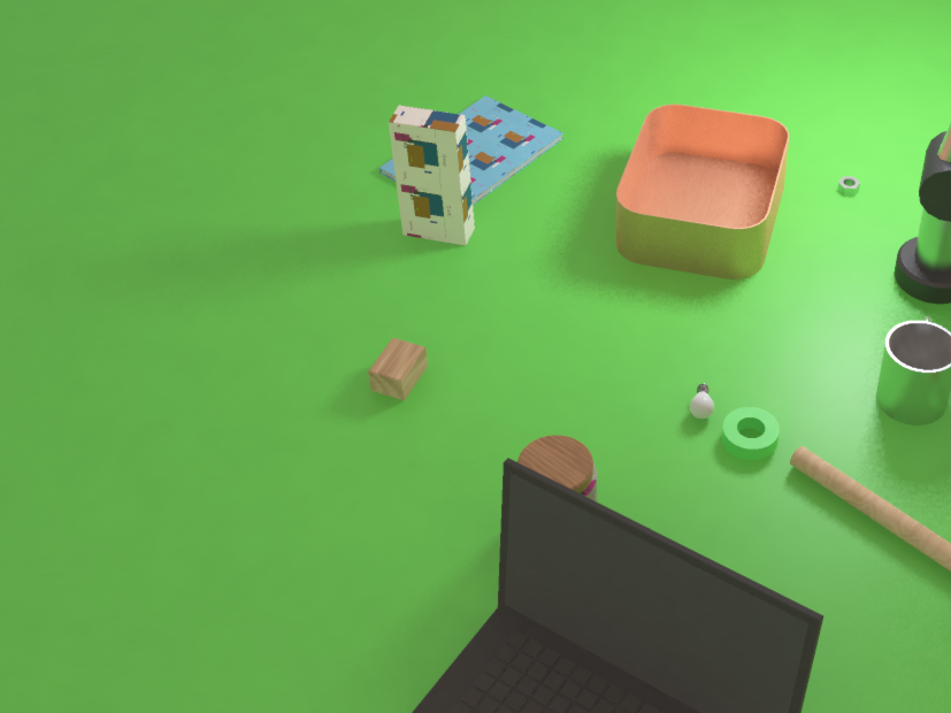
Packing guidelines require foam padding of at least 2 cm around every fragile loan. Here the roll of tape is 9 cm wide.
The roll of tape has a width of 9 cm.
